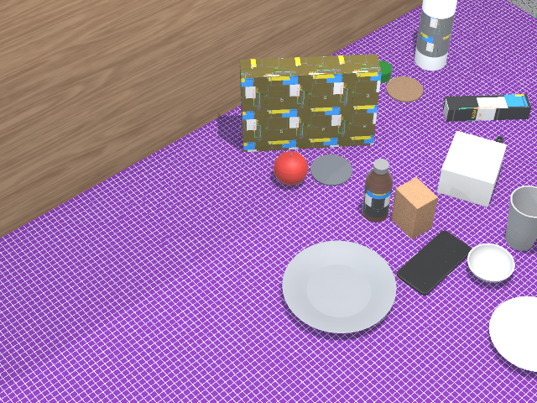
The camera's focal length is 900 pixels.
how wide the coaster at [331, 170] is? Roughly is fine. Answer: 9 centimetres
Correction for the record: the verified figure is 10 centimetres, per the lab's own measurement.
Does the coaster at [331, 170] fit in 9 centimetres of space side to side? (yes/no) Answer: No
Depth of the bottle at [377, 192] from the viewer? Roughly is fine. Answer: 202 centimetres
